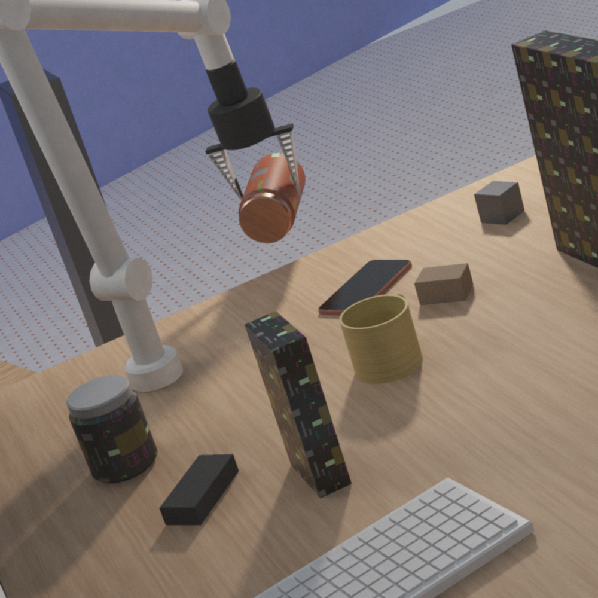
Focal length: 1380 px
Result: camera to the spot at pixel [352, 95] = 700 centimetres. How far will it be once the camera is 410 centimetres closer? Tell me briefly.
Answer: Going by the figure you gave, it's 290 centimetres.
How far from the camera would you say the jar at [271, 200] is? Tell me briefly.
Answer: Depth: 229 centimetres.
